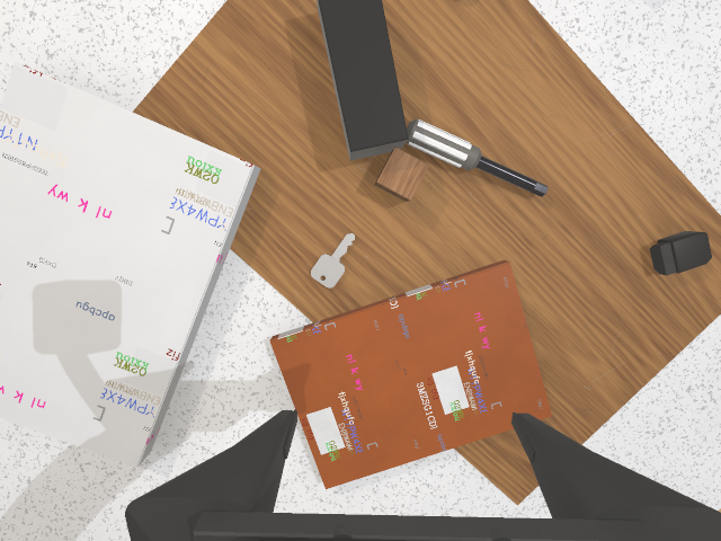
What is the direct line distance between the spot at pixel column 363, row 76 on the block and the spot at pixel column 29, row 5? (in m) About 0.241 meters
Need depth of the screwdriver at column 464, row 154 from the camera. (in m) About 0.282 meters
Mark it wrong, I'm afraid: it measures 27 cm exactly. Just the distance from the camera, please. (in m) 0.27 meters
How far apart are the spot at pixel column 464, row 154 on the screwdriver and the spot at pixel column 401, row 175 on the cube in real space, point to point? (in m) About 0.046 meters
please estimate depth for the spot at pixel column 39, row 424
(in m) About 0.284 meters
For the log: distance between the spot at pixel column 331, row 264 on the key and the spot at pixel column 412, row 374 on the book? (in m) About 0.101 meters
